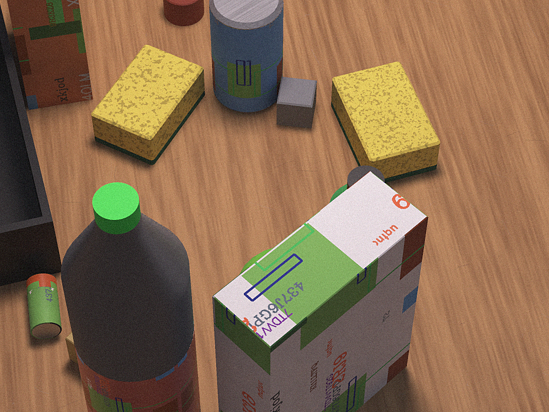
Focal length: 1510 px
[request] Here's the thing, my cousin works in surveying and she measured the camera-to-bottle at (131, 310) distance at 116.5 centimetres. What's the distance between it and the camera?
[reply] The depth is 116.5 centimetres.
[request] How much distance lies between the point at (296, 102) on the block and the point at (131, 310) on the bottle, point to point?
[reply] Straight line: 49.9 centimetres.
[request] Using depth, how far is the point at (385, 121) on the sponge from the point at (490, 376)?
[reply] Straight line: 29.7 centimetres.
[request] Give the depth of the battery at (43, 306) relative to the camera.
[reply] 146.3 centimetres.
